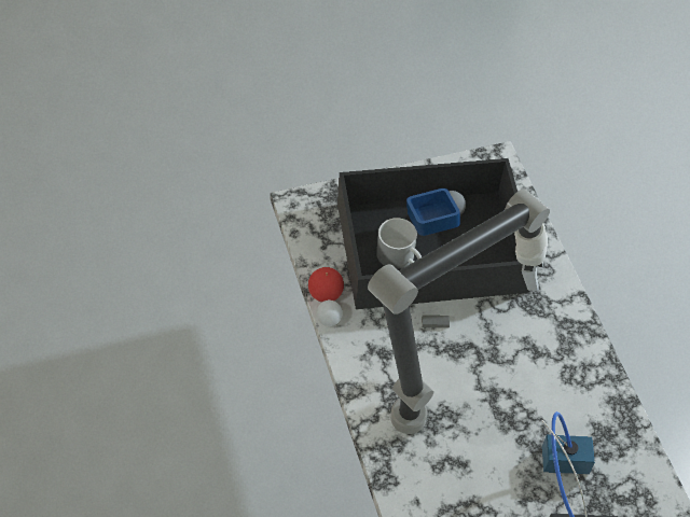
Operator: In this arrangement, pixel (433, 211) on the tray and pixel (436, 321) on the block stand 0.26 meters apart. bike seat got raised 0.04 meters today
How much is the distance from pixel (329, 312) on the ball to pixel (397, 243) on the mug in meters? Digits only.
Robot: 0.27
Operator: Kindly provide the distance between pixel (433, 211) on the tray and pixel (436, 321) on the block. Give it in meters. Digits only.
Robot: 0.26
